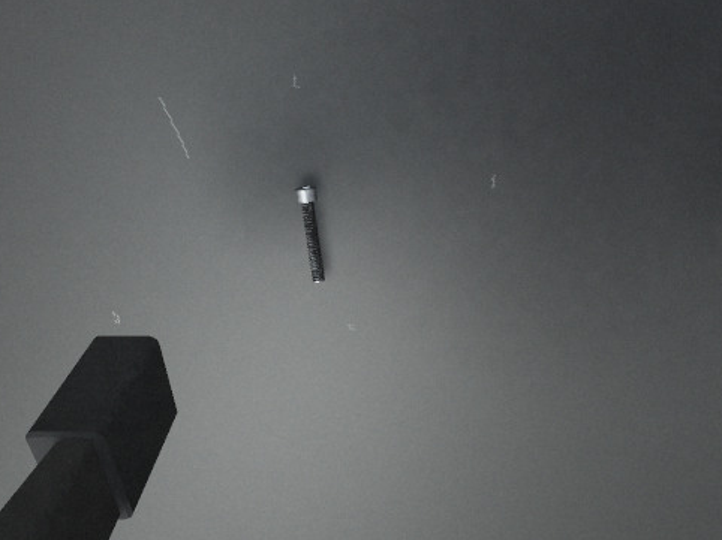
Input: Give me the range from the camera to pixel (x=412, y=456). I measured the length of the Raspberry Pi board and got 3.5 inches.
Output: 5.8 inches
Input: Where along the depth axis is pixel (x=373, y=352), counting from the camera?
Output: 5.5 inches
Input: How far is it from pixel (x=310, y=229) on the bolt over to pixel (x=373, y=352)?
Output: 1.3 inches
